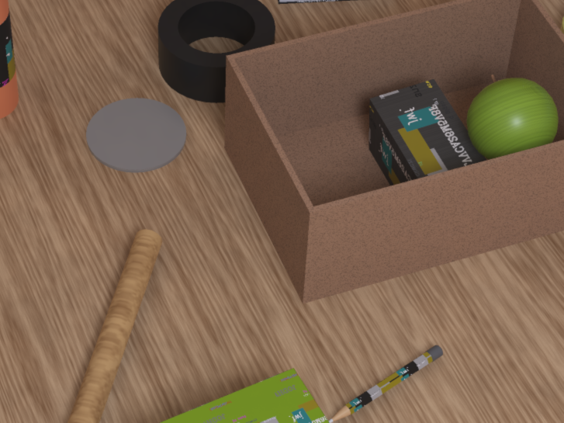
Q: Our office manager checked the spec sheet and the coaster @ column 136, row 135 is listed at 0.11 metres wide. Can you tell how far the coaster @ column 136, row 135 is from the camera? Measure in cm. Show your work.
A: Real span = 11.0 cm (from the question)
Opposite edges: (86, 135), (185, 135)
Span in the image = 185 - 86 = 99 px
Focal length ≈ 1630 px
Distance from the camera = focal length × real span / span in the image = 1630 × 11.0 / 99 = 181.1 cm
